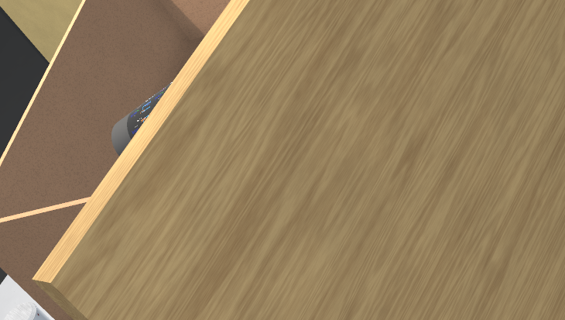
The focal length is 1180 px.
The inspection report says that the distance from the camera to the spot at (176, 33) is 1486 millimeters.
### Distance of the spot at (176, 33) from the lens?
1486 millimeters

